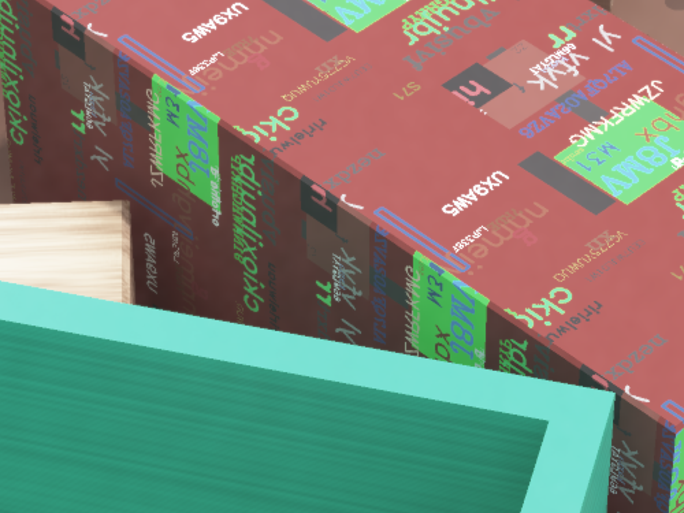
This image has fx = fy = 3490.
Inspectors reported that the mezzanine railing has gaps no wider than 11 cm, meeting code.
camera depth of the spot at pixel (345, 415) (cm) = 59.2
